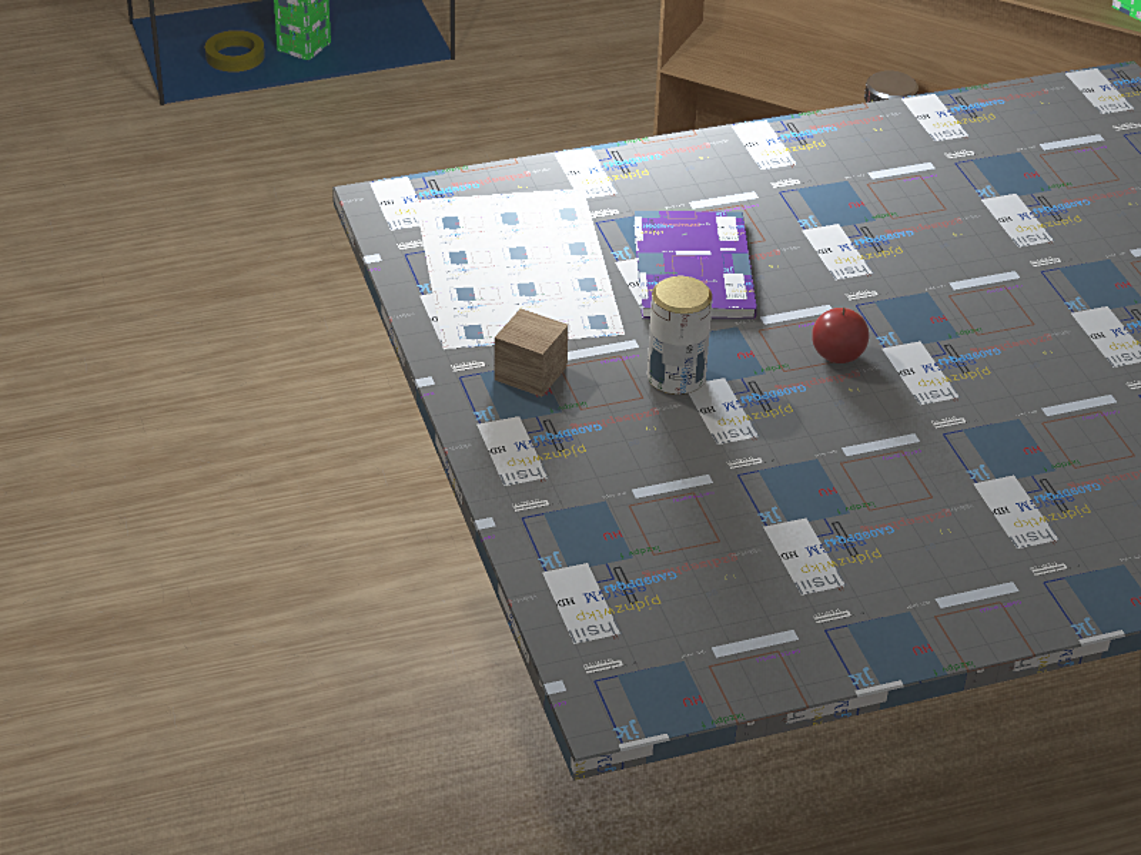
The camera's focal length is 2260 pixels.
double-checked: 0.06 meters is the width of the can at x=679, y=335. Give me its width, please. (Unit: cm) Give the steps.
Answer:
Real span = 6.0 cm (given)
There's nothing to calculate: the width is 6.0 cm.
